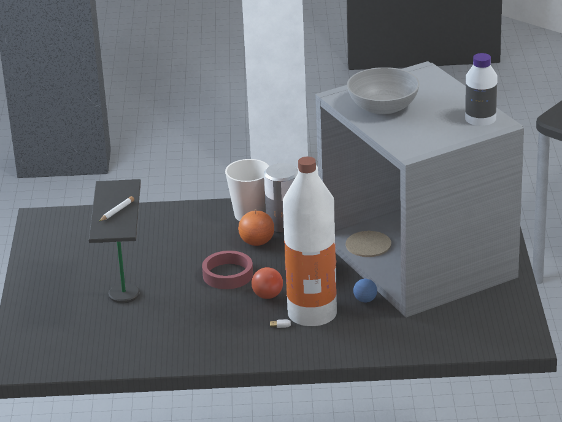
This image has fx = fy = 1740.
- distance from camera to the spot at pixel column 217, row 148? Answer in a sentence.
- That's 505 centimeters.
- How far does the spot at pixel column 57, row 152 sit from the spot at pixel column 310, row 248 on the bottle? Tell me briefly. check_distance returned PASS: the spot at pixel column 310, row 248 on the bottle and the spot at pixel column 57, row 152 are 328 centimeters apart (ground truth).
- 328 centimeters
